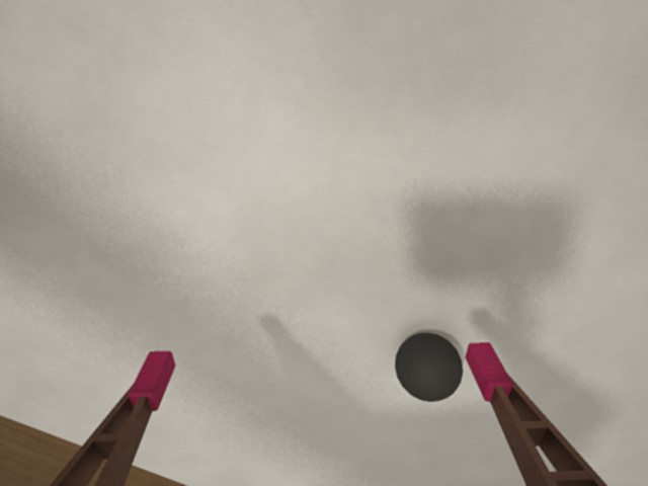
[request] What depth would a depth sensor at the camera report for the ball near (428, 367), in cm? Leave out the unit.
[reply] 17.2
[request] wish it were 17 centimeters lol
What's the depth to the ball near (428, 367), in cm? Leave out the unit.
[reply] 17.2
